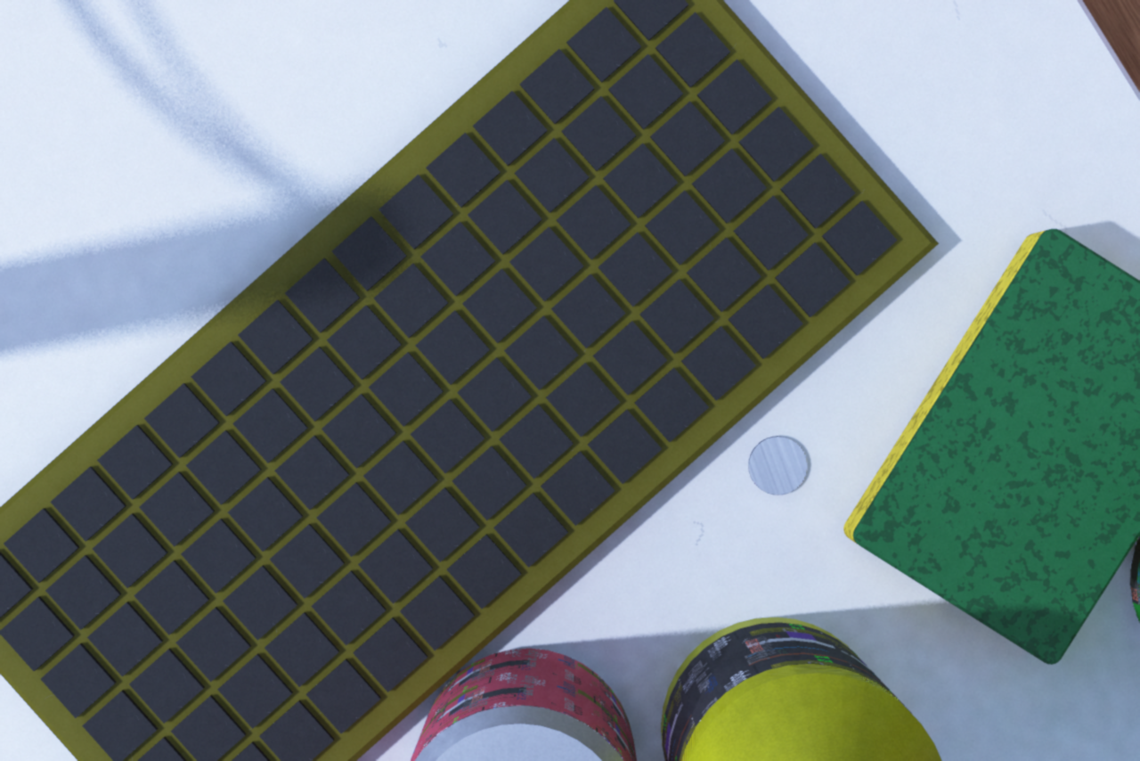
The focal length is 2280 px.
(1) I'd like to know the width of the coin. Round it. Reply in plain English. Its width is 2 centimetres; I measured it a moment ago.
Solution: From what you told me, 2 centimetres.
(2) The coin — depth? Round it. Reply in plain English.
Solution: The camera is 79 centimetres from the coin.
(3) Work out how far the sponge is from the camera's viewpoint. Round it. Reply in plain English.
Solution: 76 centimetres.
